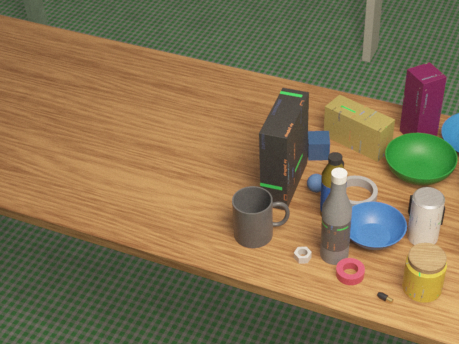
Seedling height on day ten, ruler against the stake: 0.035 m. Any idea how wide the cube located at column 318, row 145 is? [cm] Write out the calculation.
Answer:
Distance from the camera ≈ 190.8 cm
Edge pixels: (307, 145), (329, 145)
Size in the image = 329 - 307 = 22 px
Focal length ≈ 810 px
Real size = distance from the camera * size in the image / focal length = 190.8 * 22 / 810 = 5.2 cm
